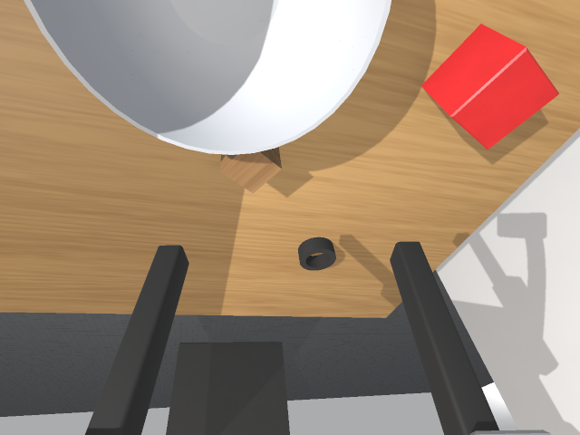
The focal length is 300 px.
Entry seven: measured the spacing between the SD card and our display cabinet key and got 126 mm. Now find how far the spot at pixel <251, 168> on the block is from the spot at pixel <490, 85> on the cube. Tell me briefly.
approx 179 mm

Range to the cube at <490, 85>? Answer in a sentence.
The cube at <490, 85> sits about 199 mm away.

